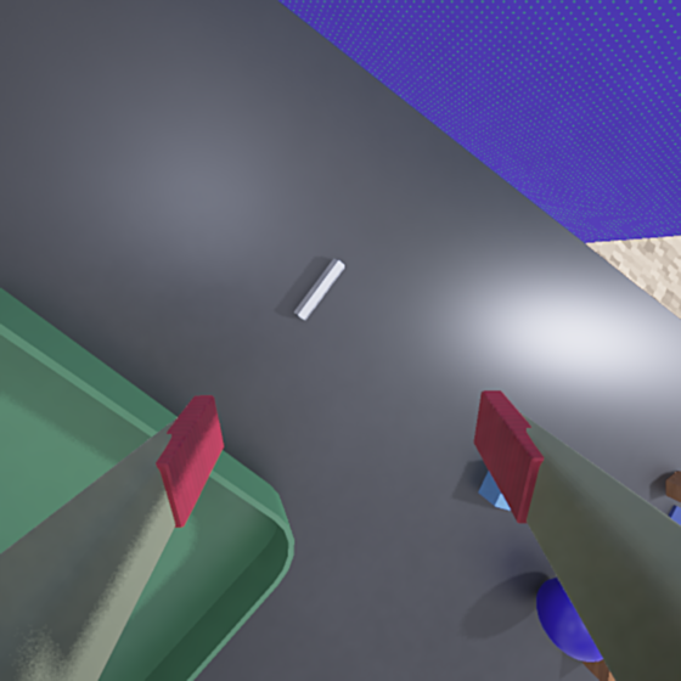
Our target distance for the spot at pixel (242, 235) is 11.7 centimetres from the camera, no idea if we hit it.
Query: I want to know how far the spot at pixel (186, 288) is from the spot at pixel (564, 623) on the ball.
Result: 44.6 centimetres
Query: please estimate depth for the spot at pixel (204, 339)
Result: 19.7 centimetres
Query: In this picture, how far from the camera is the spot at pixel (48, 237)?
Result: 16.2 centimetres
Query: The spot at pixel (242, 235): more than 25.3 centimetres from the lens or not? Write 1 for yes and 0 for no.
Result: 0
